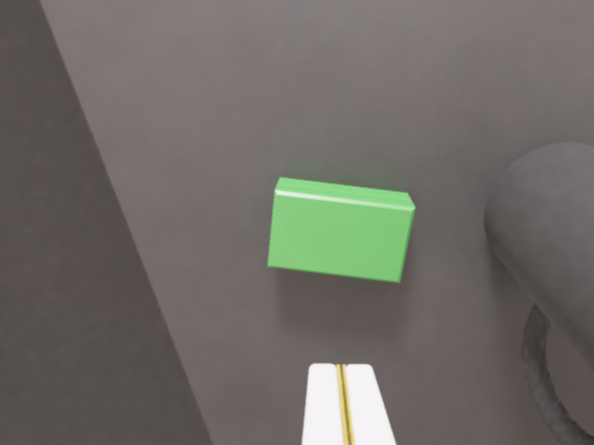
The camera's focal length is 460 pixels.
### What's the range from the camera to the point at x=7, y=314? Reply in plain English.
Estimated at 136.2 cm.

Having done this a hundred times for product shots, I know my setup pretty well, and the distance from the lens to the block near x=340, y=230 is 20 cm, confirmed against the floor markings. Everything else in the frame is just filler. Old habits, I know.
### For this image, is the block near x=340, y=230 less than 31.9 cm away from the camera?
yes

